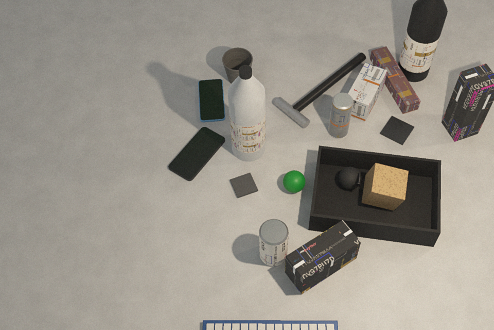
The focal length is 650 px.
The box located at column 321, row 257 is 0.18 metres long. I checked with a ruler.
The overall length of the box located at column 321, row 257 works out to 0.18 metres.
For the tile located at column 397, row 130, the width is 0.07 metres.
